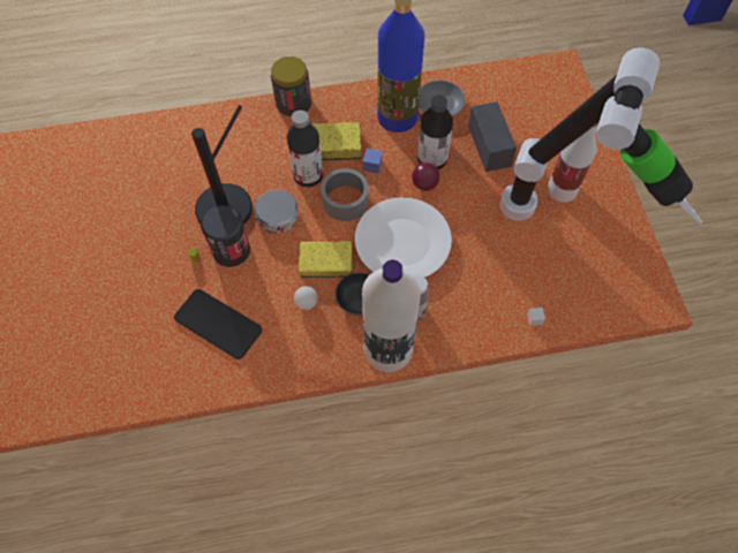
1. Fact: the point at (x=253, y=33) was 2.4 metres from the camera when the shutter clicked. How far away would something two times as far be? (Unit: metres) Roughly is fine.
4.8 metres
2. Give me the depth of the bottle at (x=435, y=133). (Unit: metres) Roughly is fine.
Around 1.2 metres
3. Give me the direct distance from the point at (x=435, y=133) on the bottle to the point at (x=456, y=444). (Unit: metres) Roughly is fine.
Around 0.9 metres
